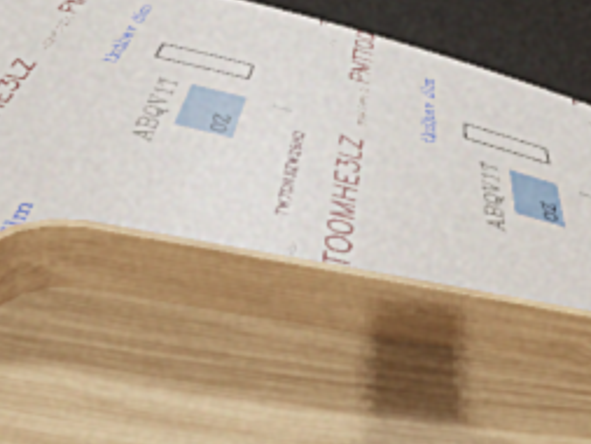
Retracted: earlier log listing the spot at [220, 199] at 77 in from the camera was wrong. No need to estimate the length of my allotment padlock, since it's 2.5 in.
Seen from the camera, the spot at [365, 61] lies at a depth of 16 in.
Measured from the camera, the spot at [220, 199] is 12 in away.
